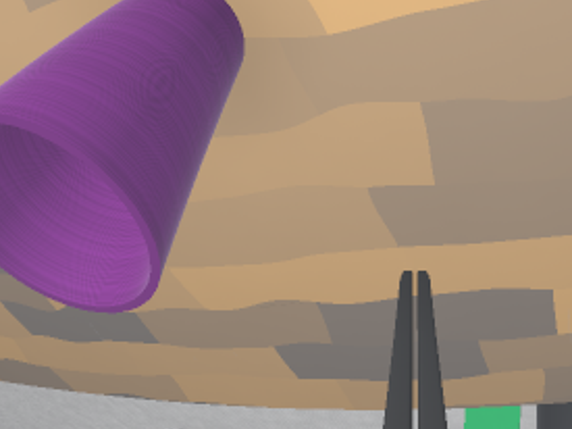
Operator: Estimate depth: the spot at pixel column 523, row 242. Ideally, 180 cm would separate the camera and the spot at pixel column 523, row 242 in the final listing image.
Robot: 27.1 cm
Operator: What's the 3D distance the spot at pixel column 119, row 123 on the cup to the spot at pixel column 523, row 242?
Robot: 19.3 cm
